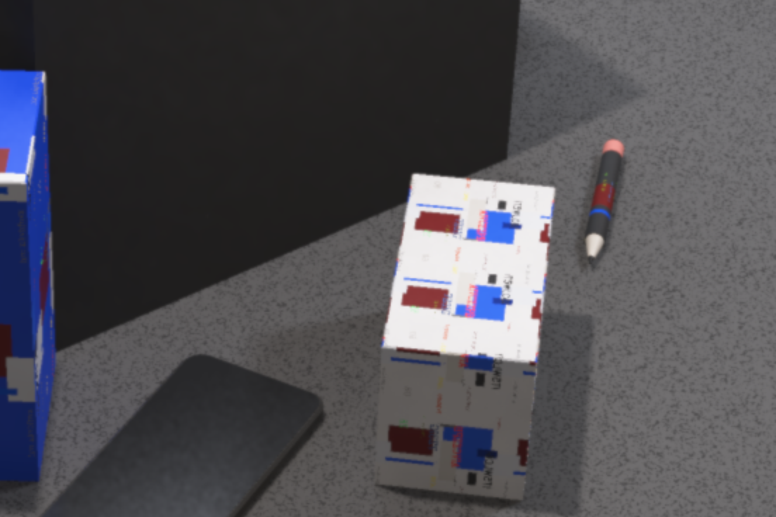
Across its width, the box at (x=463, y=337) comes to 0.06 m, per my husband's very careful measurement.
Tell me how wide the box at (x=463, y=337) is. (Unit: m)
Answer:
0.06 m.
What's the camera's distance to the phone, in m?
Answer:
1.11 m.
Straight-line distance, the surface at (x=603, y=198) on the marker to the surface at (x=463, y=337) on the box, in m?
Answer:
0.21 m.
